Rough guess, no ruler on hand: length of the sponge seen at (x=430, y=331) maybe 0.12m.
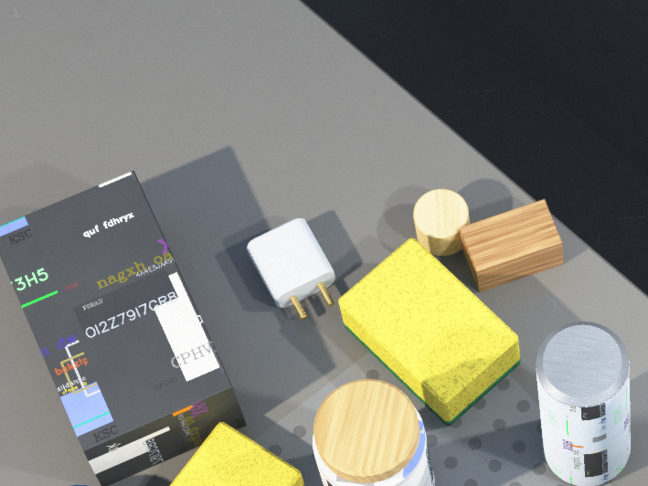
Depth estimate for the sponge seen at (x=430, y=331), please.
1.65m.
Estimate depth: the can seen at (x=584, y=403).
1.53m.
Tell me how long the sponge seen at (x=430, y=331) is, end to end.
0.1m.
